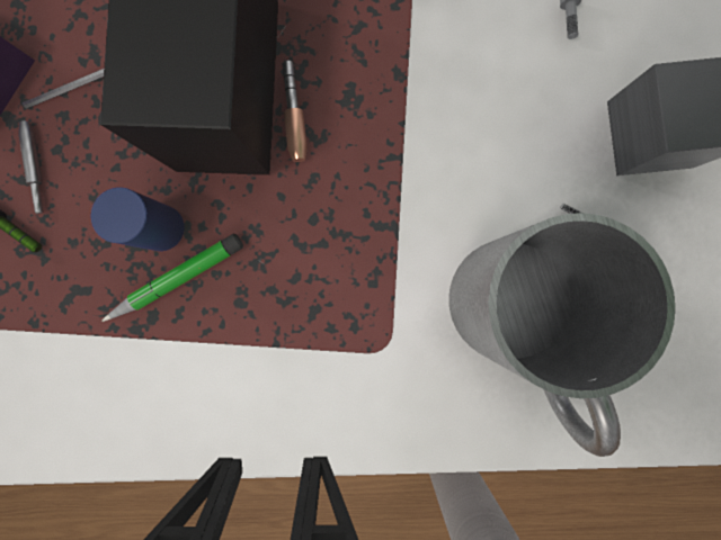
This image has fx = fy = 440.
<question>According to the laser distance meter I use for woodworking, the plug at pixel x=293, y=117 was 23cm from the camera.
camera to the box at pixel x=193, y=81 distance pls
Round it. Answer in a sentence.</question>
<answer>Seen from the camera, the box at pixel x=193, y=81 lies at a depth of 17cm.</answer>
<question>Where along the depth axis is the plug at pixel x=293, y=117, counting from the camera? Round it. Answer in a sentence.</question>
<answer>The plug at pixel x=293, y=117 sits 23cm from the camera.</answer>
